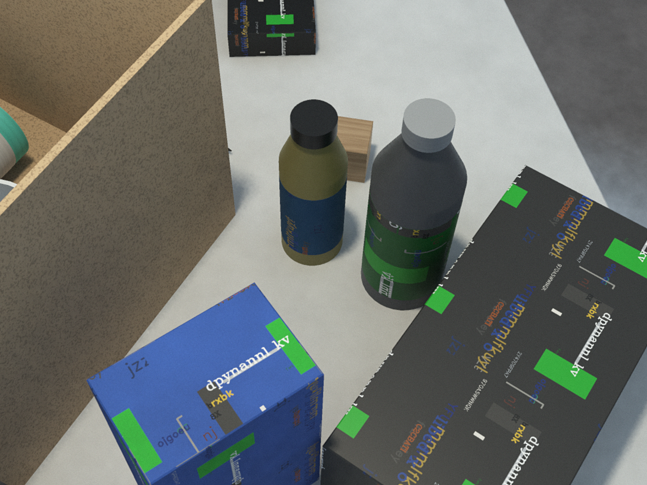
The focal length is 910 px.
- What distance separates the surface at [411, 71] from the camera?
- approx. 77.7cm
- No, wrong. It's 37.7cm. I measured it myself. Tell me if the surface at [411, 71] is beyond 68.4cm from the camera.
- no
